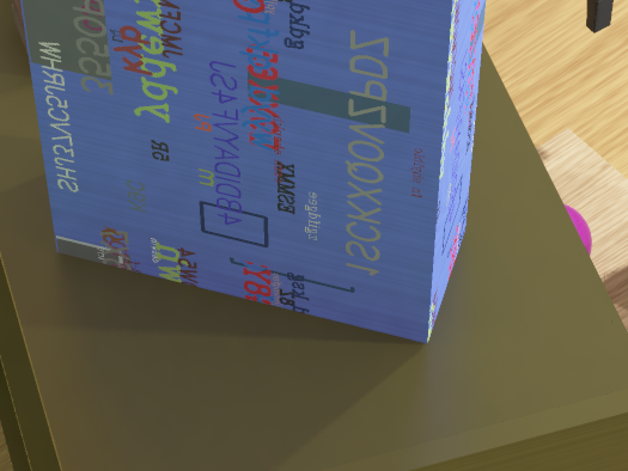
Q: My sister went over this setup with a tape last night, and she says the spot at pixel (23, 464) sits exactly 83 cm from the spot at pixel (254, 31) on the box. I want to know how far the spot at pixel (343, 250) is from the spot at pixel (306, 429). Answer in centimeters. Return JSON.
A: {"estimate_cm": 8.4}
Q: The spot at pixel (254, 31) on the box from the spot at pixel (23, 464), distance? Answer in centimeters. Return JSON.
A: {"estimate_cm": 83}
